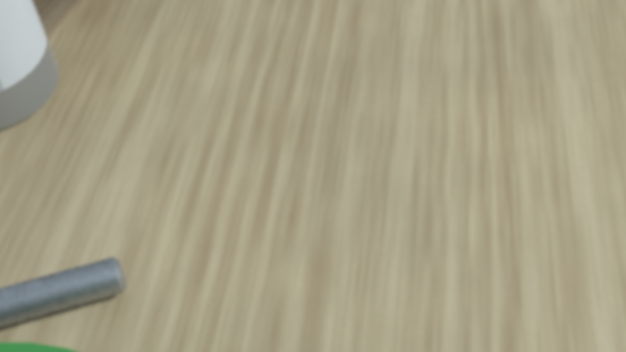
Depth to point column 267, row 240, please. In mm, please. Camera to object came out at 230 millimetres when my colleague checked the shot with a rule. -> 230 millimetres
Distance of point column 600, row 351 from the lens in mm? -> ~201 millimetres
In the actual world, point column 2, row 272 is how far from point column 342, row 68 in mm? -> ~133 millimetres
